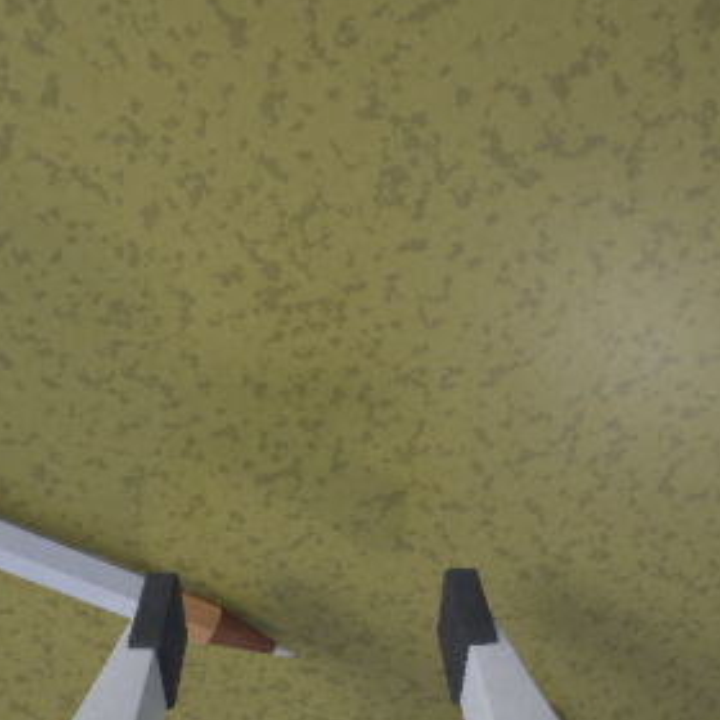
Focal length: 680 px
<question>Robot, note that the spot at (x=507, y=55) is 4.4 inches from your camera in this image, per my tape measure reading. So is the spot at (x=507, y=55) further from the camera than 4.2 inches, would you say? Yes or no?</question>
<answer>Yes.</answer>
